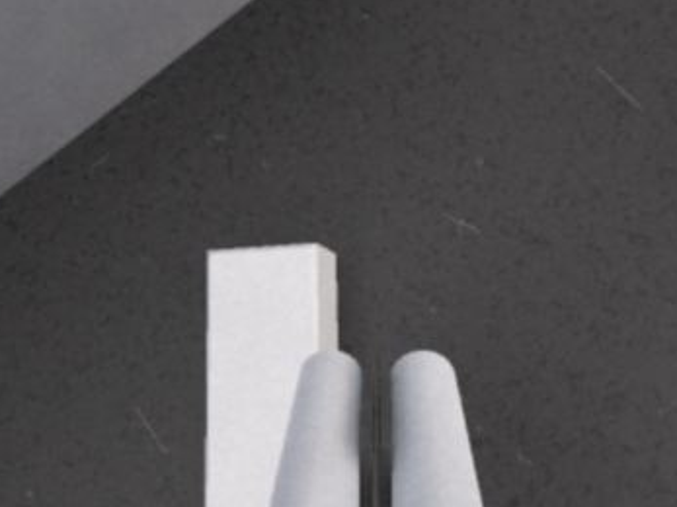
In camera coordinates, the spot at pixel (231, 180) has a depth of 250 millimeters.
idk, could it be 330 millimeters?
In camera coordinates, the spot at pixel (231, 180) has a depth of 250 millimeters.
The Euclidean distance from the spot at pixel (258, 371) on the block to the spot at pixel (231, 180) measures 75 millimeters.
